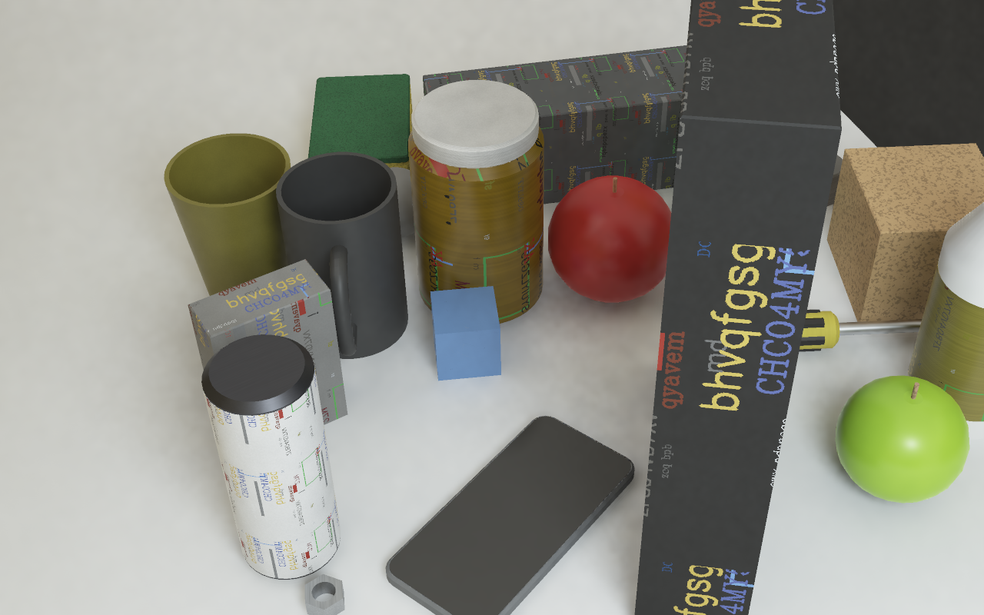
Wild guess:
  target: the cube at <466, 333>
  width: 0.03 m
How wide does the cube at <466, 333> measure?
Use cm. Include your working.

Depth ≈ 76.3 cm
Edge pixels: (434, 336), (500, 330)
Size in the image = √((500 - 434)² + (336 - 330)²) = 66 px
Focal length ≈ 1290 px
True size = depth × size in the image / focal length = 76.3 × 66 / 1290 = 3.9 cm
